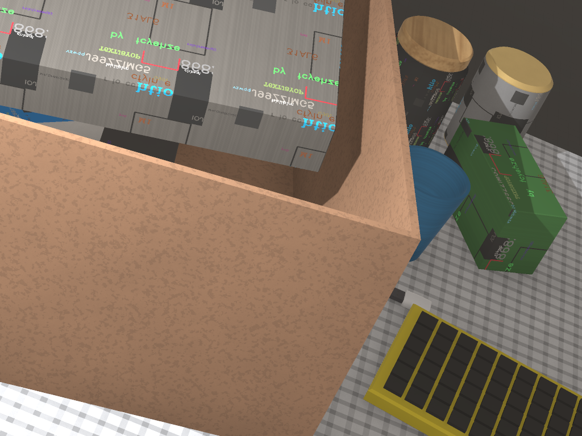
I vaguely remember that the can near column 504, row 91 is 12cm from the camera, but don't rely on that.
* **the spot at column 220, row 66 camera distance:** 103cm
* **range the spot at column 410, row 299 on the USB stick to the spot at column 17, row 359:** 38cm
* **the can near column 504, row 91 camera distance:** 135cm
